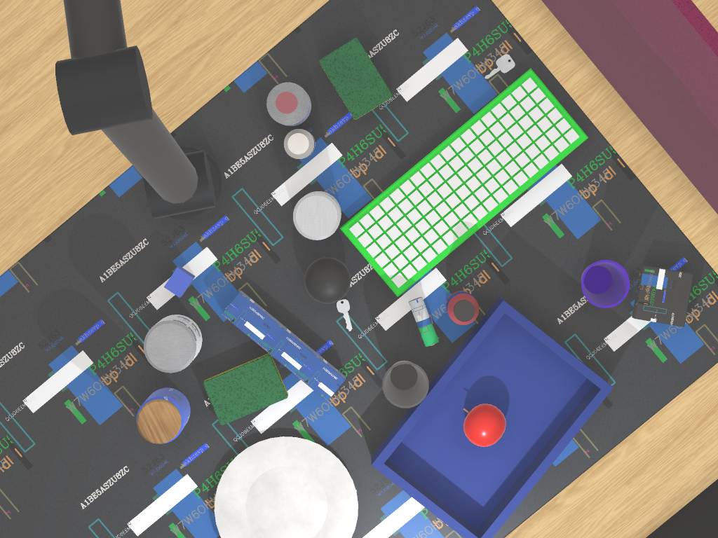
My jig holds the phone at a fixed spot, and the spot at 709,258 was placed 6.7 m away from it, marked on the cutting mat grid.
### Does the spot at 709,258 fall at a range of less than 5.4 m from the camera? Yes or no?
no

